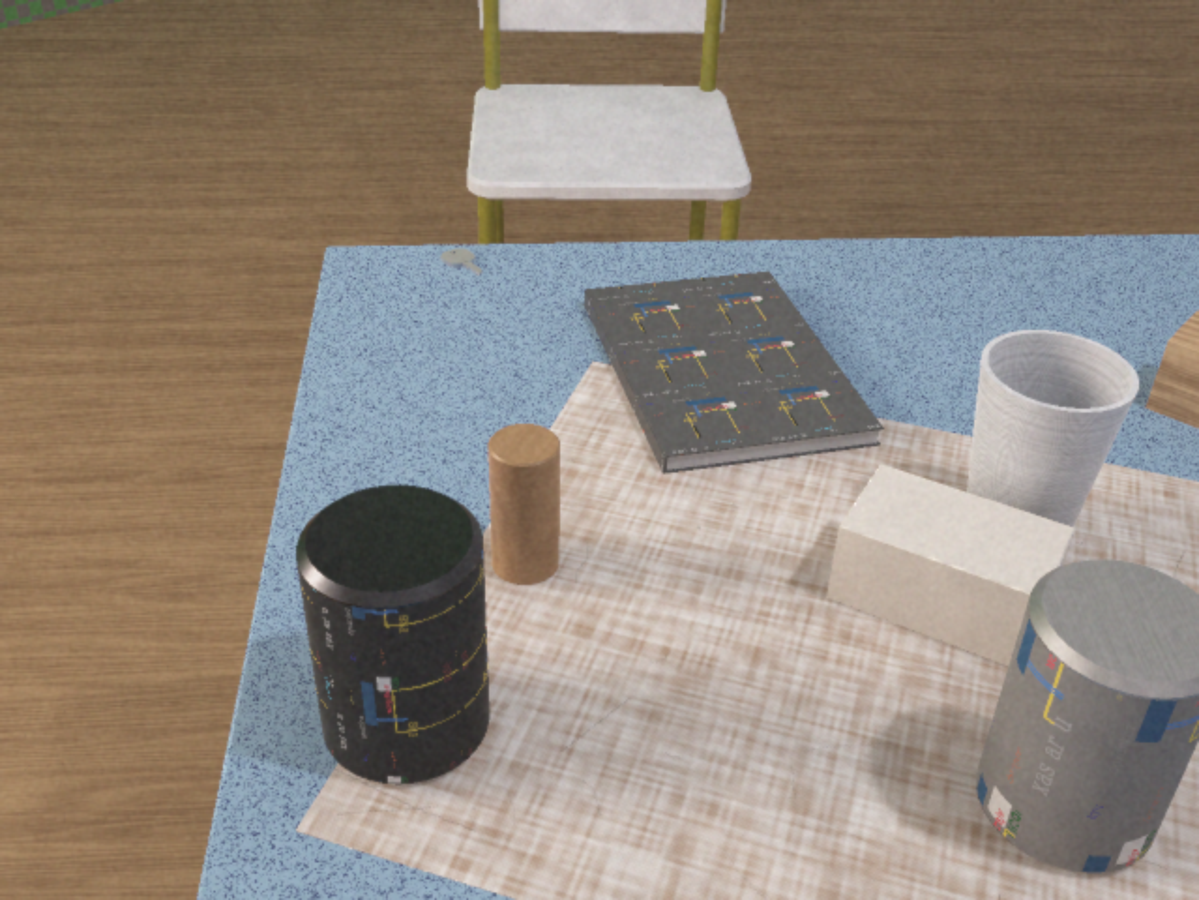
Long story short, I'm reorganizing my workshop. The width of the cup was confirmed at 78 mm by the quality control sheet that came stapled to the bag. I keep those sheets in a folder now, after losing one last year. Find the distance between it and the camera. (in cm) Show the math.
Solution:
Real size = 7.8 cm, as given
Edges: (977, 398), (1112, 443)
Size in pixels = sqrt((1112 - 977)**2 + (443 - 398)**2) = 142 px
Focal length ~ 1280 px
Distance = focal length * real size / size in pixels = 1280 * 7.8 / 142 = 70.3 cm
